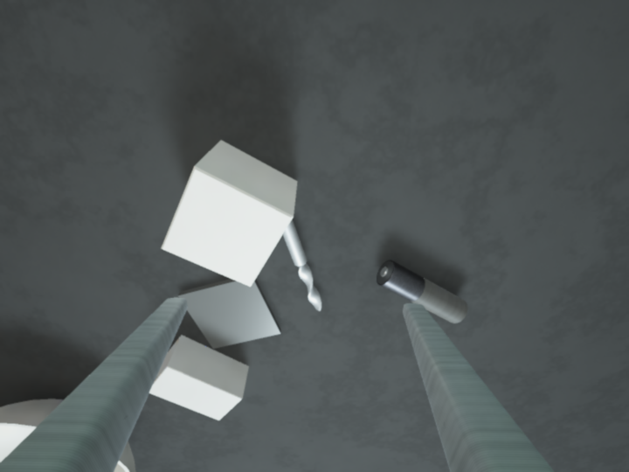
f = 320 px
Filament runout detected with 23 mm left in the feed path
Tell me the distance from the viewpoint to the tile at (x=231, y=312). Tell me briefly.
About 232 mm from the camera.
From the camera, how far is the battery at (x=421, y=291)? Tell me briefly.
Close to 208 mm.
